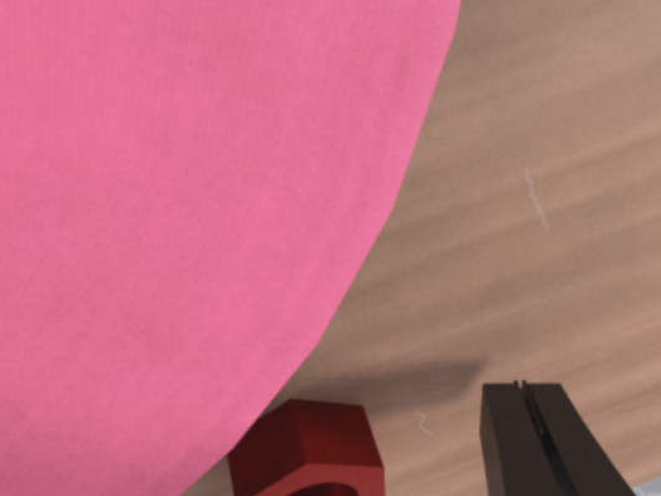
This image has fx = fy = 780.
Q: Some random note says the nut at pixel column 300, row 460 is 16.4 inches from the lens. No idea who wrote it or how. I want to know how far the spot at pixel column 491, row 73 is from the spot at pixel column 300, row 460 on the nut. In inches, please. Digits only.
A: 2.7
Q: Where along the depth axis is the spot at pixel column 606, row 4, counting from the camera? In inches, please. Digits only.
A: 3.9
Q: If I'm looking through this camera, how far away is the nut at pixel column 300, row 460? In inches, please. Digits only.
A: 5
